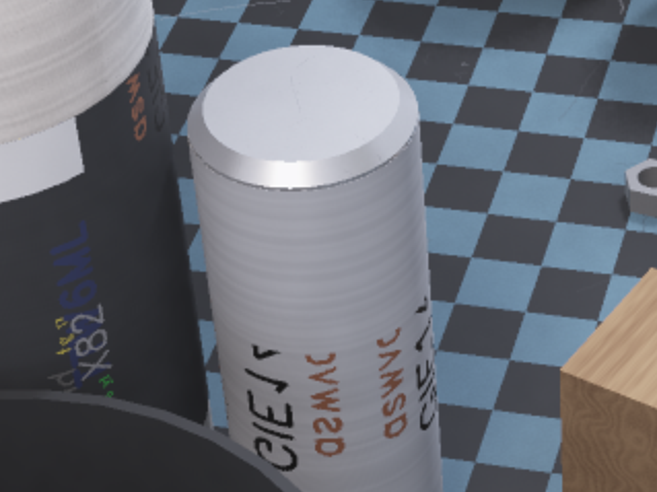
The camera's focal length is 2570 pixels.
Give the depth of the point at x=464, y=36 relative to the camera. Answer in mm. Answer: 837
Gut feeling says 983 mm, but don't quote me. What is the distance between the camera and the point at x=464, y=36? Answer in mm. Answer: 837
